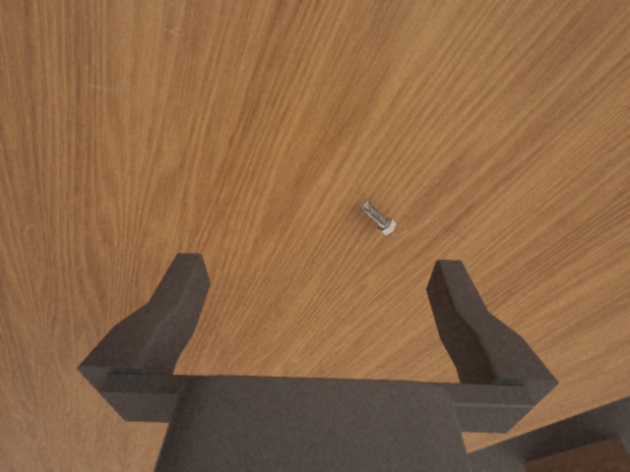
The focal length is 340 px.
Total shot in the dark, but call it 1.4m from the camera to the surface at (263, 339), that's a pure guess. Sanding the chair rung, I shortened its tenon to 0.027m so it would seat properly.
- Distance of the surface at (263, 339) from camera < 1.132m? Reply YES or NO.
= YES
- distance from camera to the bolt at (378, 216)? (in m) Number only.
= 0.159
